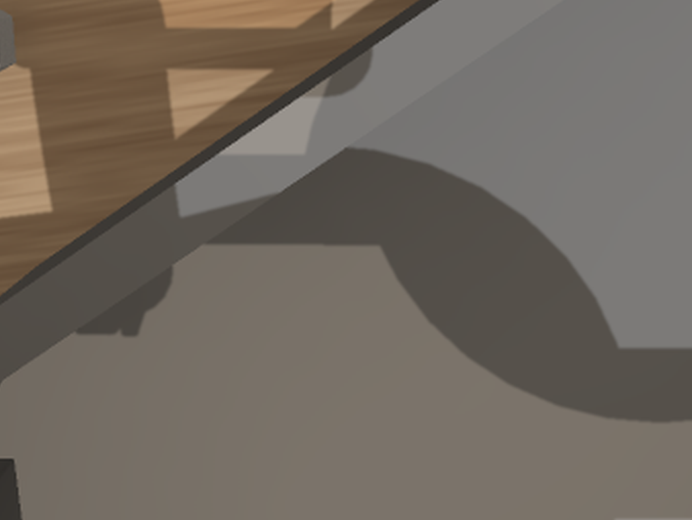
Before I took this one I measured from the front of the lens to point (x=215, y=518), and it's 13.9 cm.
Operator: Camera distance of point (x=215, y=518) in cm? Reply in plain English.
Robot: Point (x=215, y=518) is at a depth of 13.9 cm.
